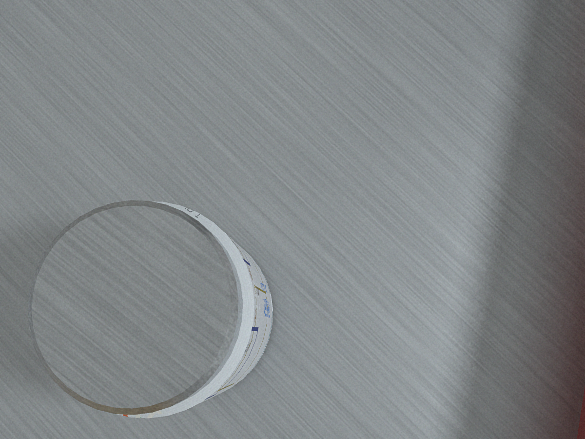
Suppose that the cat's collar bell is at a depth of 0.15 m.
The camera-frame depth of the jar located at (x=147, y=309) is 0.232 m.
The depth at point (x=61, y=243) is 0.236 m.
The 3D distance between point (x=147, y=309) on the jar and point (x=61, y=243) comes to 0.033 m.
